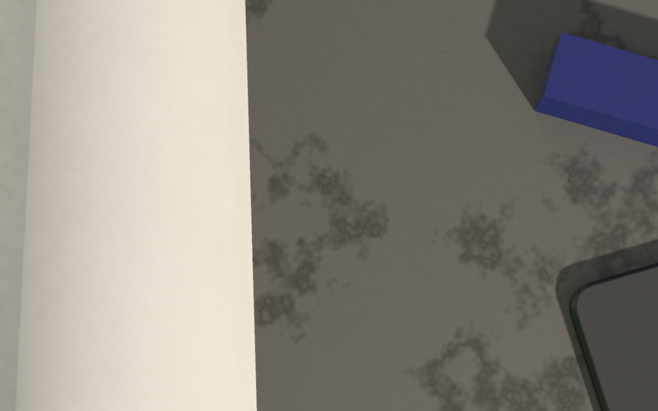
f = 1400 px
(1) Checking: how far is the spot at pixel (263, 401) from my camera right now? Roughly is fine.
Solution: approx. 58 centimeters
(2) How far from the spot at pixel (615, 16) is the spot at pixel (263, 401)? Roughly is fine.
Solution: approx. 23 centimeters
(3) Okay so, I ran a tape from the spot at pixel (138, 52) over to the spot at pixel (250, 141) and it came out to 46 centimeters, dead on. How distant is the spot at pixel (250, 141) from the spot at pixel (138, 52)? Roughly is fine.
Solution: 46 centimeters
